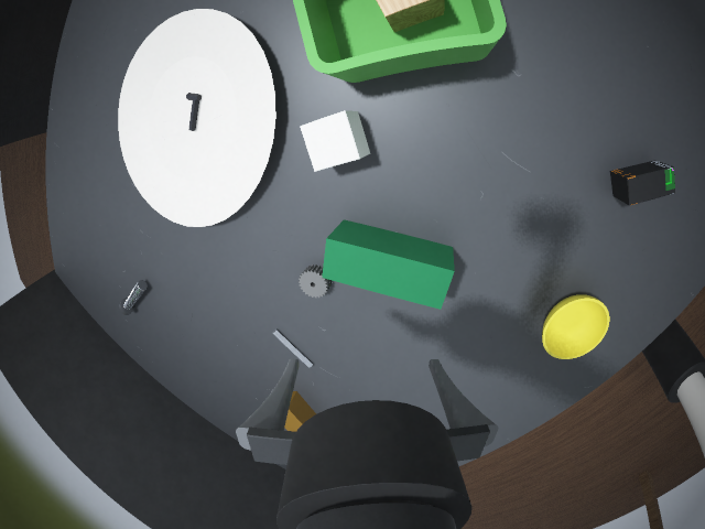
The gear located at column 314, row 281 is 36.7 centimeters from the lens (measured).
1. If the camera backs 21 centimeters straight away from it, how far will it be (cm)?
57.7 centimeters
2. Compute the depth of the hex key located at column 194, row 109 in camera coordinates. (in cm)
30.9 centimeters
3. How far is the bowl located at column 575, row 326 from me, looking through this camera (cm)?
31 centimeters
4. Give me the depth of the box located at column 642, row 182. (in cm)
19.2 centimeters
